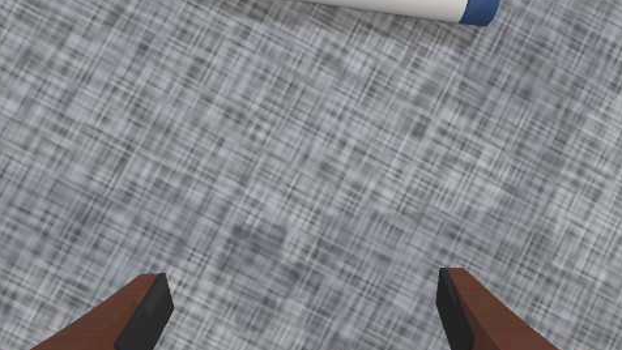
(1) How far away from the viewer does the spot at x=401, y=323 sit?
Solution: Roughly 15.7 cm.
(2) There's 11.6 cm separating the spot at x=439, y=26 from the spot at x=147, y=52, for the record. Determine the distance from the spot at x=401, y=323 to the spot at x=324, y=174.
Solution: I get 6.6 cm.
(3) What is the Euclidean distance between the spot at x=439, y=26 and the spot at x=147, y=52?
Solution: Straight line: 11.6 cm.
